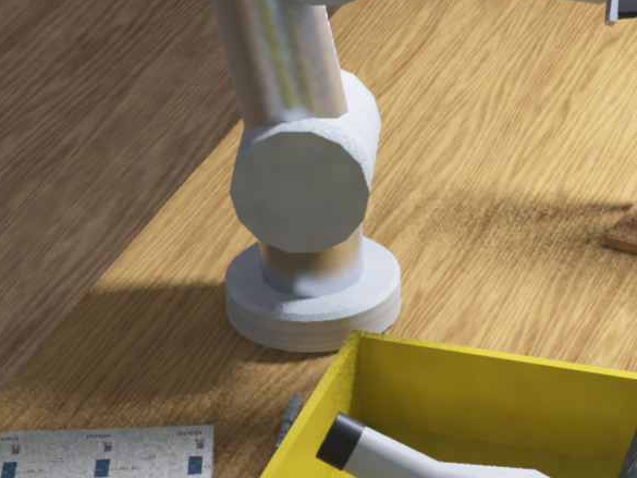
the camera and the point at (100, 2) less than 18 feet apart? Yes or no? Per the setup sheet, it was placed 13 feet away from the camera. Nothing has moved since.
Yes
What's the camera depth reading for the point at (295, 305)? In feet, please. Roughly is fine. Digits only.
5
